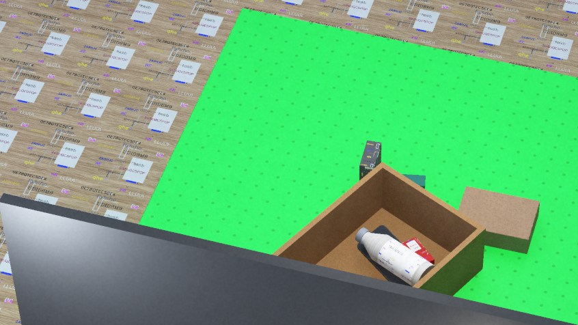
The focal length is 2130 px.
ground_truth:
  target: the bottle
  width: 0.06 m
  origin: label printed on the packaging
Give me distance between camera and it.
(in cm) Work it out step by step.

Real span = 6.0 cm (given)
Edge pixels: (384, 267), (400, 243)
Span in pixels = sqrt((400 - 384)**2 + (267 - 243)**2) = 29 px
Distance = focal length * real span / span in pixels = 2130 * 6.0 / 29 = 440.7 cm
